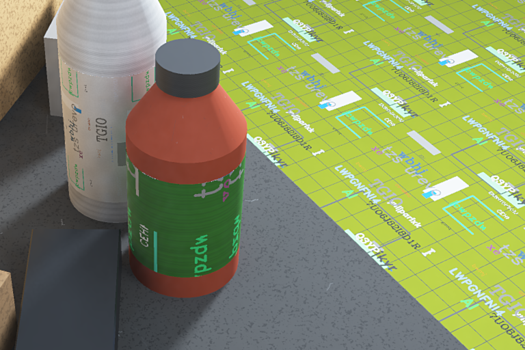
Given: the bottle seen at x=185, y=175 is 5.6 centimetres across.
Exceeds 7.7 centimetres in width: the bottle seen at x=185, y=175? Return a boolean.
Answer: False
